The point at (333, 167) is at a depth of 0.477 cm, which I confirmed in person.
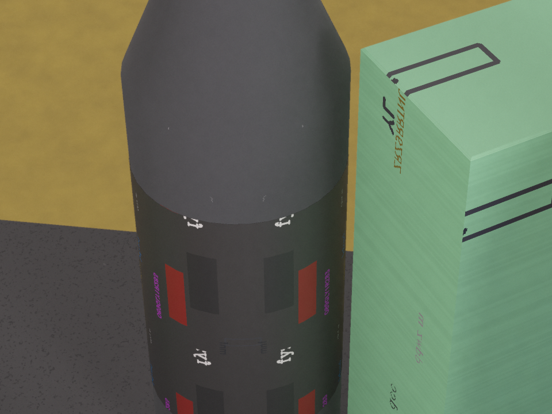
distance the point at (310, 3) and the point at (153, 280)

0.121 m

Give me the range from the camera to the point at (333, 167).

I think there's been a mix-up: it looks like 0.477 m, not 0.477 cm.

